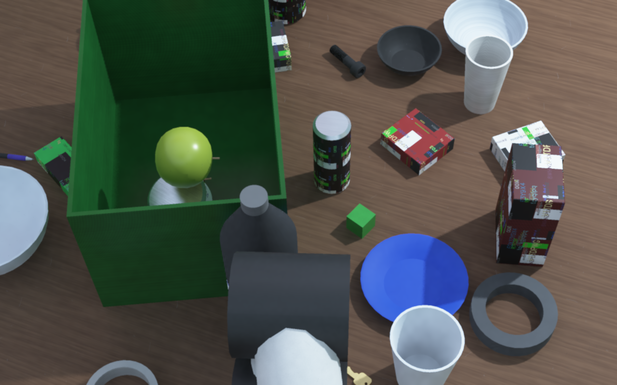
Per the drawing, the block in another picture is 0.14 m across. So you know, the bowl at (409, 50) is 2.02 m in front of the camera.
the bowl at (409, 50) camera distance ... 2.02 m
